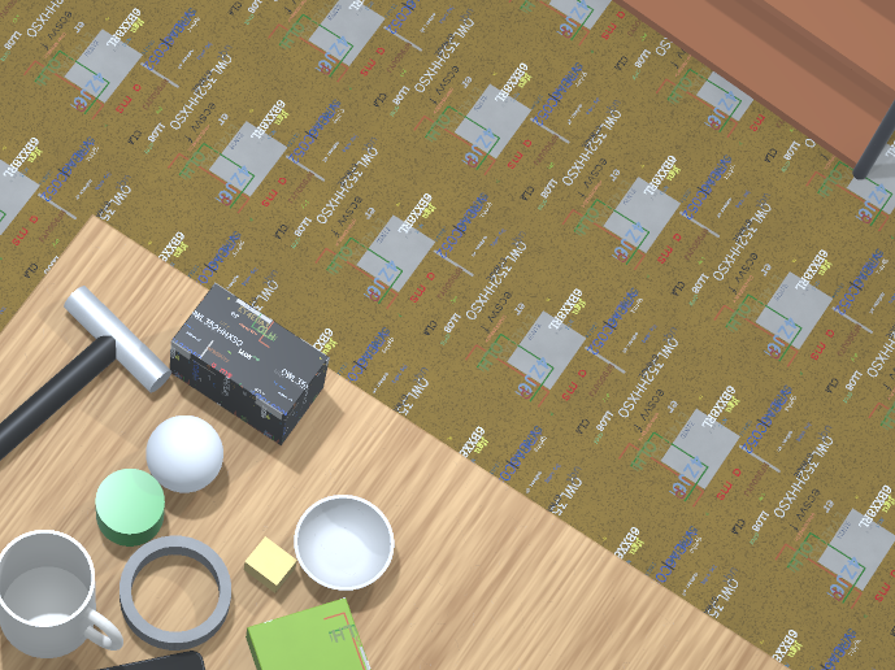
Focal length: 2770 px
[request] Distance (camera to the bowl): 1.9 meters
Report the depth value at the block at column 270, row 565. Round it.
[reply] 1.9 meters
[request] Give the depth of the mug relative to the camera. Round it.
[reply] 1.9 meters
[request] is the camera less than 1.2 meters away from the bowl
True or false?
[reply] false
